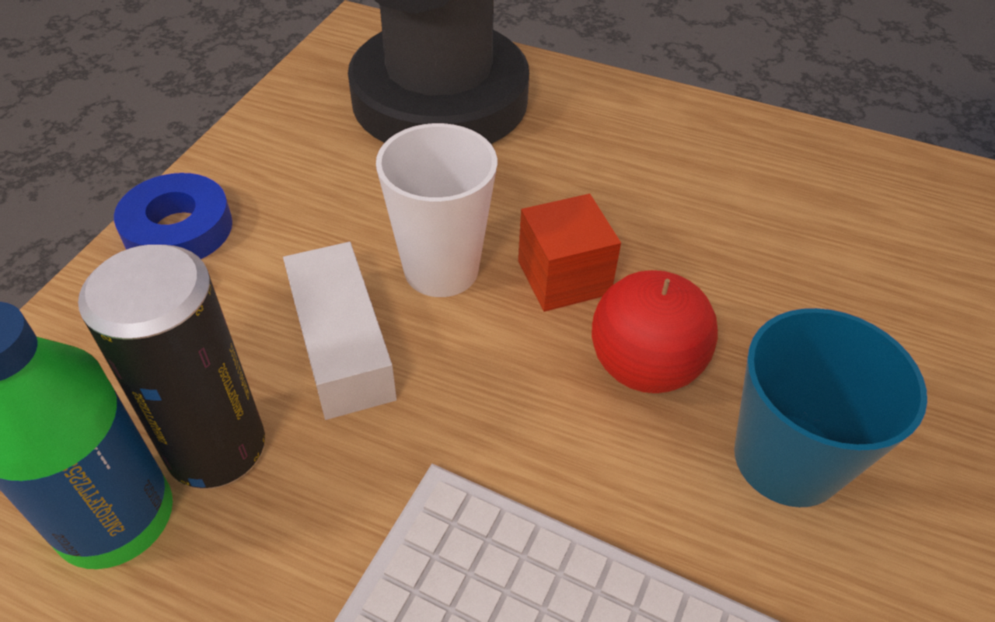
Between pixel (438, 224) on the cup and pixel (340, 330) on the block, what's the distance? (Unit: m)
0.081 metres

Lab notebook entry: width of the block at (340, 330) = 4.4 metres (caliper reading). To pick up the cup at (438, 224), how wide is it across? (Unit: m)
0.06 metres

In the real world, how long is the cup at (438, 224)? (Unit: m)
0.104 metres

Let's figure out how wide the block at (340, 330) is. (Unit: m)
Roughly 0.041 metres. The 4.4 metres figure must have the wrong number or unit.

